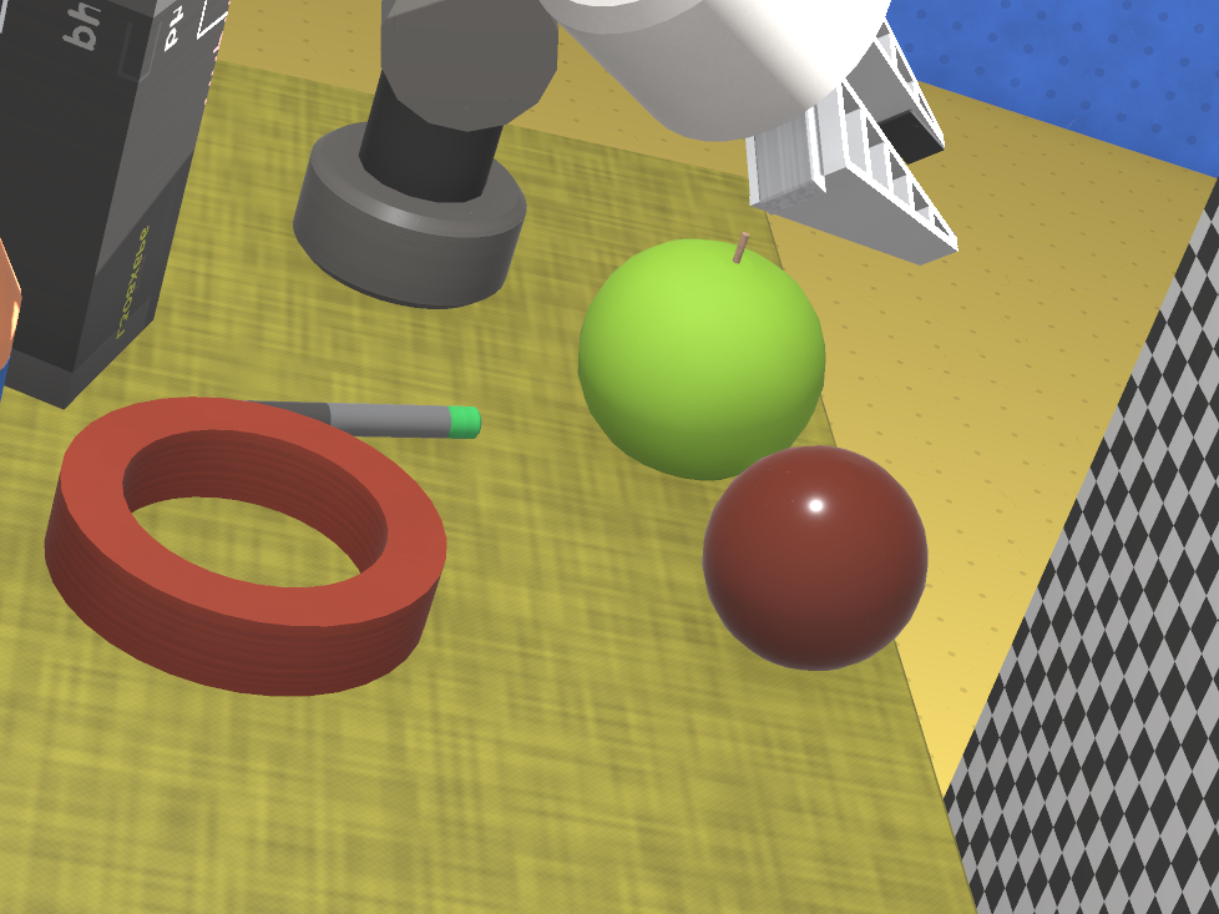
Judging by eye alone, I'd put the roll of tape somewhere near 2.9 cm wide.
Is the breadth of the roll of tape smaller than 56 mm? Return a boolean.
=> False
